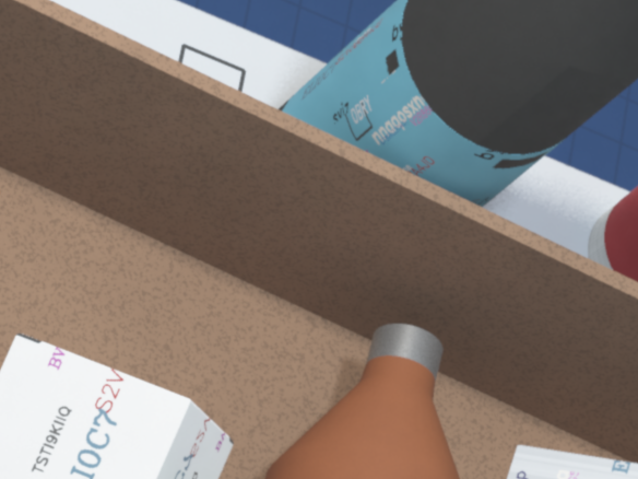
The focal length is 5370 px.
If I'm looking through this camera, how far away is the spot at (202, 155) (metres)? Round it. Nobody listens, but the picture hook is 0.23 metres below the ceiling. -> 2.2
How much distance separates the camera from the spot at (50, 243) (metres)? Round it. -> 2.2
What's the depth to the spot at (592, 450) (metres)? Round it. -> 2.3
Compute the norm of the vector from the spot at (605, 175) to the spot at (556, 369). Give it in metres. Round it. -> 1.3
